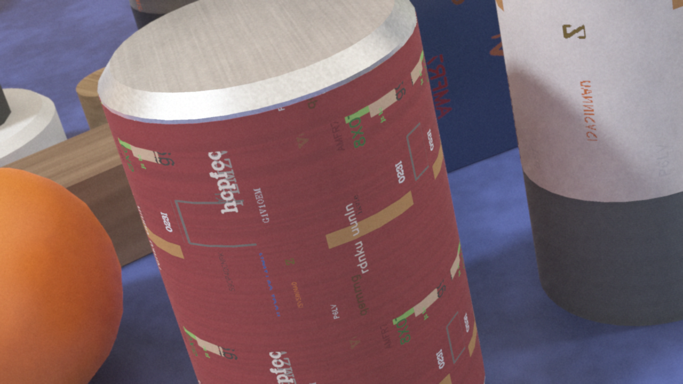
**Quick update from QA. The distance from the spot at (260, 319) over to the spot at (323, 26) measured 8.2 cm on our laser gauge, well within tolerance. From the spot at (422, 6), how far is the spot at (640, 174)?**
Approximately 14.9 cm.

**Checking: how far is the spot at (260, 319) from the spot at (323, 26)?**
8.2 cm.

